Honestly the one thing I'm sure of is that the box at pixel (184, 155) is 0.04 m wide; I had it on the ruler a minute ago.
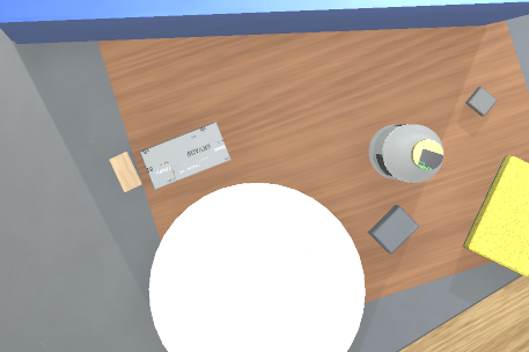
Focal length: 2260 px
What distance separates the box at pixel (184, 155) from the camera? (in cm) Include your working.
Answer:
Real size = 4.0 cm (as stated)
Endpoints: (178, 137), (192, 174)
Size in the image = sqrt((192 - 178)^2 + (174 - 137)^2) = 40 px
Distance = focal length * real size / size in the image = 2260 * 4.0 / 40 = 226.0 cm
